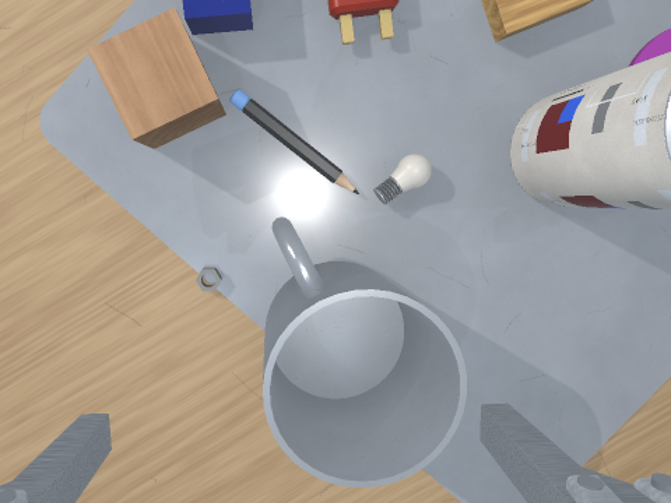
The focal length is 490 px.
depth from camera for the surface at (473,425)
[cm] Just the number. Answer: 31.8
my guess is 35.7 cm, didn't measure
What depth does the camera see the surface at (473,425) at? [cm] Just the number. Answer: 31.8
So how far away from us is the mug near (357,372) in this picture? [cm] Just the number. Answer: 30
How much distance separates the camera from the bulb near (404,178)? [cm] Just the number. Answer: 27.8
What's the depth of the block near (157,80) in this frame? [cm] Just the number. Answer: 22.6
